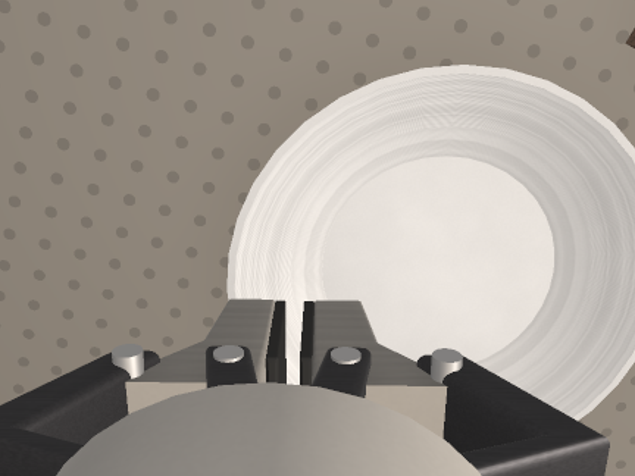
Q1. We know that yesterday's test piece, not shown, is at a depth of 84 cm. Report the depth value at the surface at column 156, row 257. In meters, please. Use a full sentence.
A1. The scene depth at the surface at column 156, row 257 is 0.301 m.

